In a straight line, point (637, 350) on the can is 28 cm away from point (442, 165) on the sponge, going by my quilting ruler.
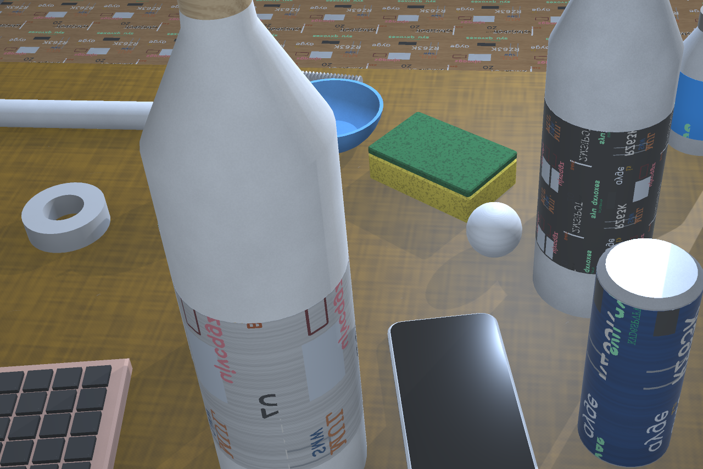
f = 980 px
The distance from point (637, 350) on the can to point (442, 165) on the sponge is 28 cm.
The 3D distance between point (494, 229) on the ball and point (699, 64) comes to 21 cm.
